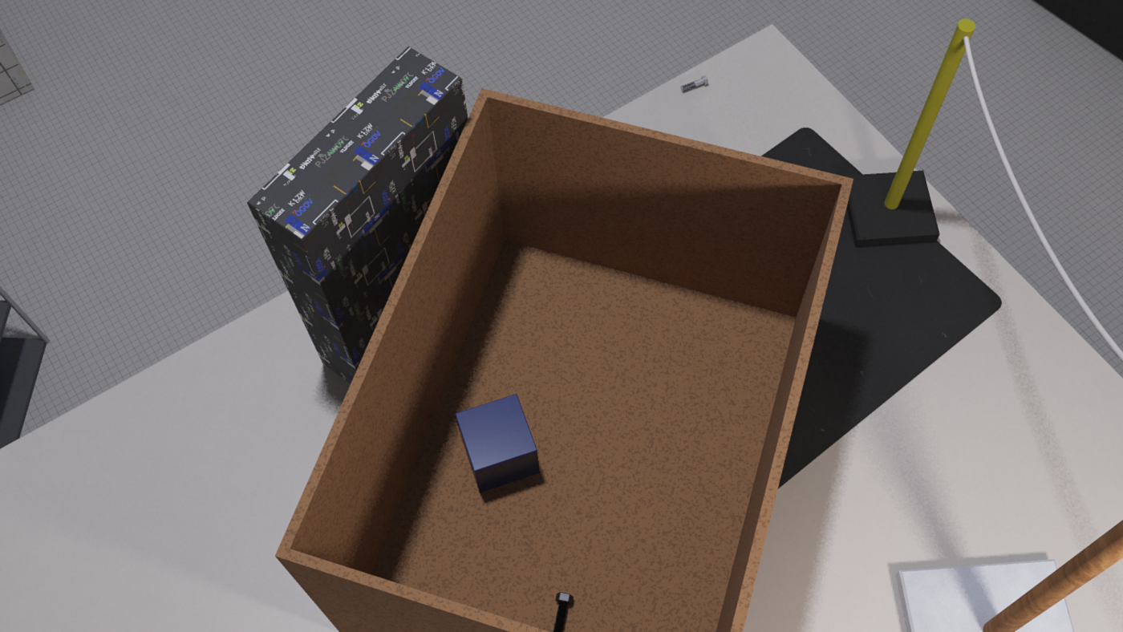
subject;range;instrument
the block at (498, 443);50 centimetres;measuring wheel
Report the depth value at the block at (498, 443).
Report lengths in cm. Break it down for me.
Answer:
Distance from the camera ≈ 50.0 cm (given)
No estimate is needed, so the answer is 50.0 cm.
